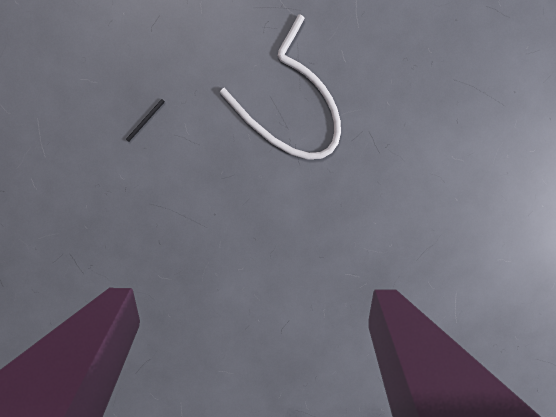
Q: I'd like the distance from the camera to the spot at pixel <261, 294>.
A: 0.381m.
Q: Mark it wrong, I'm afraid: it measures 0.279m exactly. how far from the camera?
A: 0.279m.
